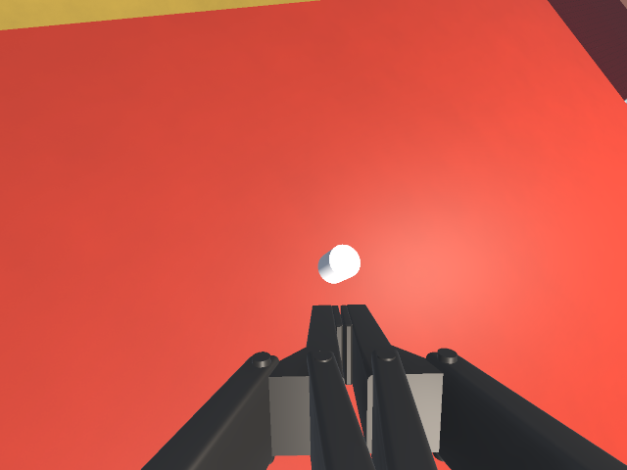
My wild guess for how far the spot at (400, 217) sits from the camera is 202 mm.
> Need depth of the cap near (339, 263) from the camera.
205 mm
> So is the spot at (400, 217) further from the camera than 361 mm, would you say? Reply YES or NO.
NO
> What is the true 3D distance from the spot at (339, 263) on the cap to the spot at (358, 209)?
63 mm
